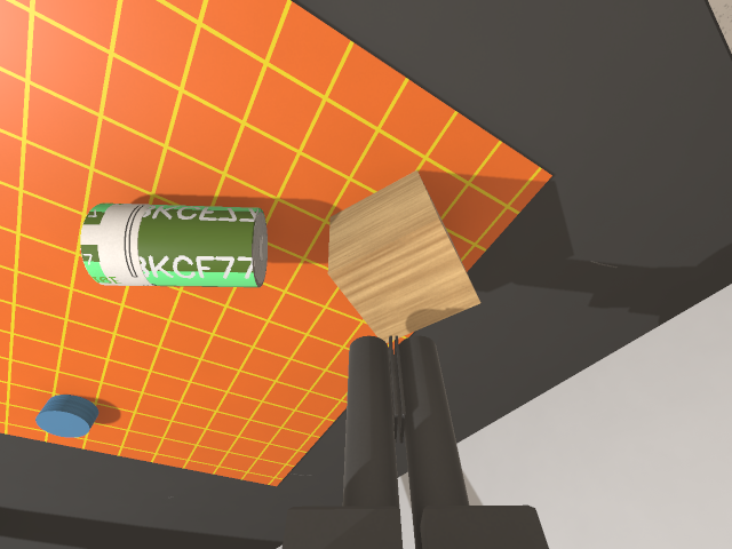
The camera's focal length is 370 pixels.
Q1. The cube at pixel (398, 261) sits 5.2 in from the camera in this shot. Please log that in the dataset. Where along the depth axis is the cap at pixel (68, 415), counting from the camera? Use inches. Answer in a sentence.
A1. The depth of the cap at pixel (68, 415) is 8.8 in.

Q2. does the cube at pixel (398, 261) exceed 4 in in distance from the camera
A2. yes

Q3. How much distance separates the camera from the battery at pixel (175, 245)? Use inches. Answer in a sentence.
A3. Along the camera's viewing axis, the battery at pixel (175, 245) is 5.4 in out.

